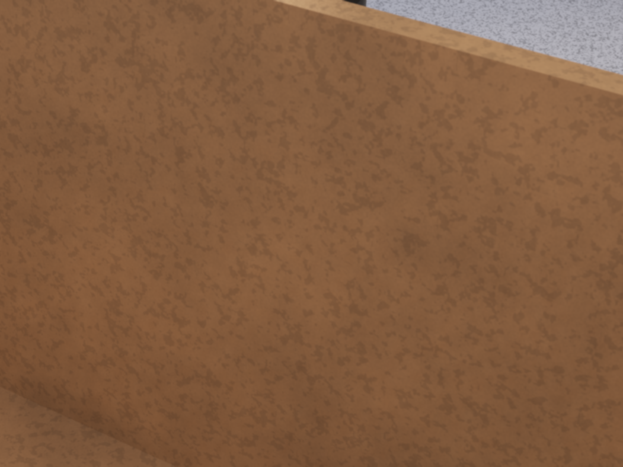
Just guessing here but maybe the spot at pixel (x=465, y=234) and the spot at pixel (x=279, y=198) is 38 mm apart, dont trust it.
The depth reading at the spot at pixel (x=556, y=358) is 378 mm.
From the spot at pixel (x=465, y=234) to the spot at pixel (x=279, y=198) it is 66 mm.
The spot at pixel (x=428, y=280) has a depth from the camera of 387 mm.
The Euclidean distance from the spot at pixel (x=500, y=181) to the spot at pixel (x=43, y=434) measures 252 mm.
